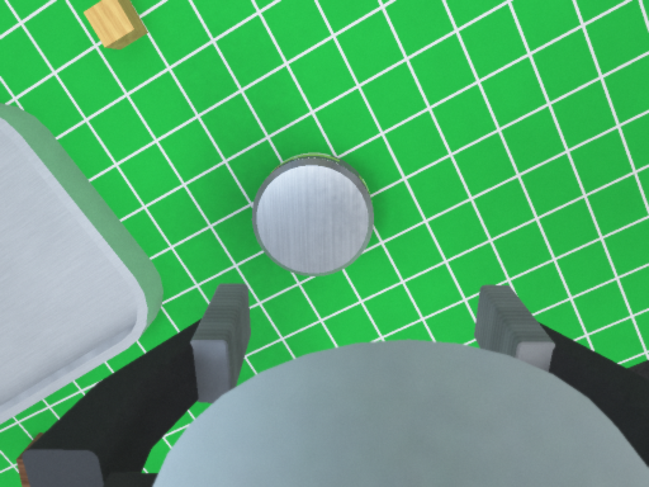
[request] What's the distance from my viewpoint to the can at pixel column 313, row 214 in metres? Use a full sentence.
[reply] In camera coordinates, the can at pixel column 313, row 214 has a depth of 0.332 meters.
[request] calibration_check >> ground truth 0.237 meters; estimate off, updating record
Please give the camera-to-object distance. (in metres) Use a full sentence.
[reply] The camera sees the can at pixel column 313, row 214 at a depth of 0.237 meters.
